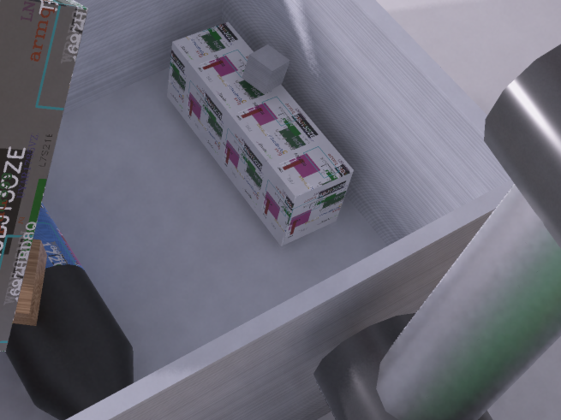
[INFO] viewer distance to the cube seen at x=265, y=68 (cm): 88.9
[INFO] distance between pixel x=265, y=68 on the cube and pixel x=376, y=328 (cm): 33.9
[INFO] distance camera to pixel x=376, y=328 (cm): 62.1
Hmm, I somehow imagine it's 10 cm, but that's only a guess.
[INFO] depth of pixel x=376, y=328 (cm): 62.1
